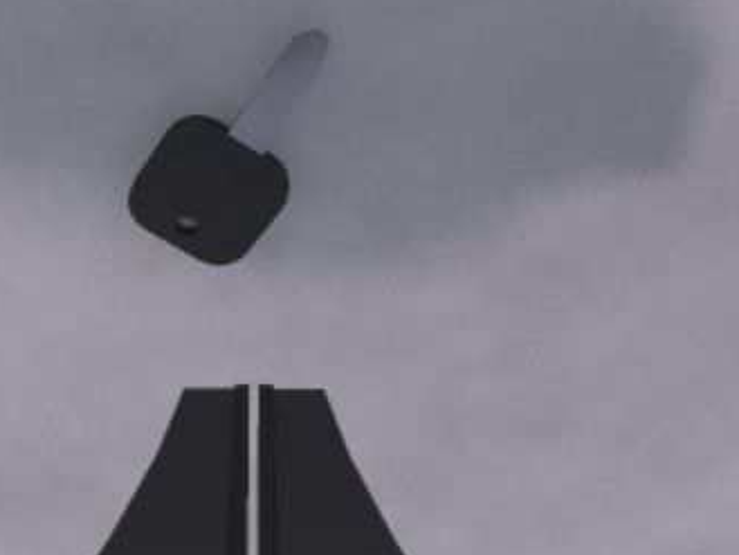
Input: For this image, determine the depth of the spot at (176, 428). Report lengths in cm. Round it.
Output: I'd estimate 7 cm.
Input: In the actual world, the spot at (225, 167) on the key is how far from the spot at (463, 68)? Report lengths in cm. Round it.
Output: Just about 4 cm.
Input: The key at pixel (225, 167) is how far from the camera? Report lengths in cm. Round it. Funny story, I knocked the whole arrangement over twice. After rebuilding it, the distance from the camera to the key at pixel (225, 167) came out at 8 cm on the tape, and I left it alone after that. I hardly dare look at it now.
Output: It's 8 cm, as stated.
